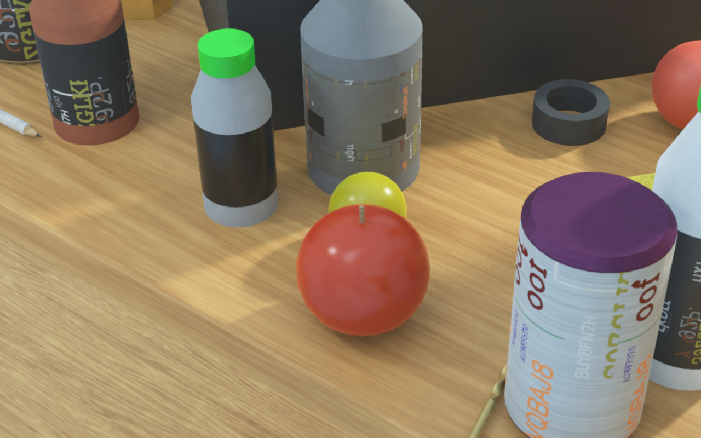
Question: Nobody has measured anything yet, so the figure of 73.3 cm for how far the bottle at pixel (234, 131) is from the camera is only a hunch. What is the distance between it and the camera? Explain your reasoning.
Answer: Real size ≈ 11.7 cm
Edge pixels: (223, 29), (245, 226)
Apparent size = √((245 - 223)² + (226 - 29)²) = 198 px
Focal length ≈ 1200 px
Distance = focal length · real size / apparent size = 1200 · 11.7 / 198 = 70.9 cm
